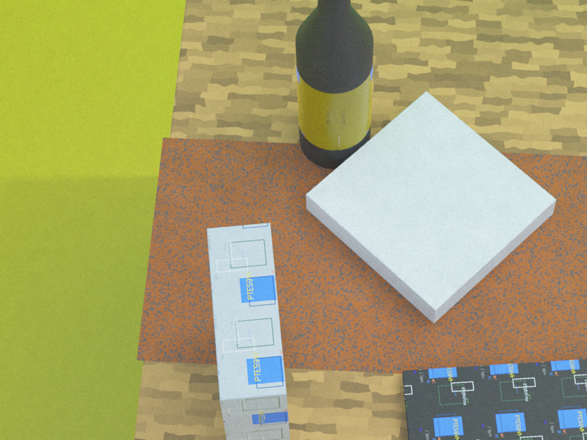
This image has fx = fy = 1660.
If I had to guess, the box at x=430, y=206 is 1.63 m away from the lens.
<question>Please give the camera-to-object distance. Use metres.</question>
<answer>1.69 m.</answer>
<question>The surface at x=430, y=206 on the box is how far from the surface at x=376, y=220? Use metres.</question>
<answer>0.06 m.</answer>
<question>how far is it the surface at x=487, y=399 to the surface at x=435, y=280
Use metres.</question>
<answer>0.13 m.</answer>
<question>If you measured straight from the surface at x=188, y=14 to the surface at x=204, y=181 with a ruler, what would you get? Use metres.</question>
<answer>0.21 m.</answer>
